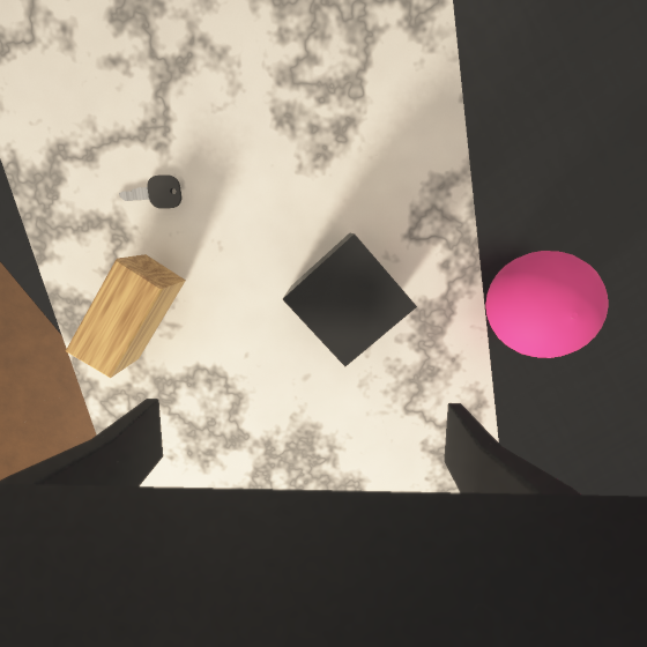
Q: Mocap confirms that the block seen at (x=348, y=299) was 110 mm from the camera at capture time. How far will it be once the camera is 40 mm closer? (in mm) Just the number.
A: 70
